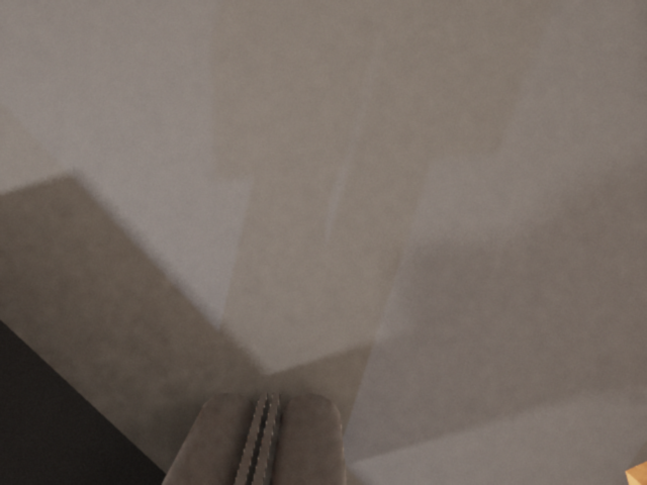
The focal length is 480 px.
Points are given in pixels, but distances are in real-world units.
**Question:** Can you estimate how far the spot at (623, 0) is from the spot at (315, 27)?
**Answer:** 6.7 cm.

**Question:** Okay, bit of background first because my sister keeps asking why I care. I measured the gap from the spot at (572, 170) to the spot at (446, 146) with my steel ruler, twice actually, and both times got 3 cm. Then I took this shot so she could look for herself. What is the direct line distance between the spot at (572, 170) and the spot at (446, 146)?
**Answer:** 3 cm.

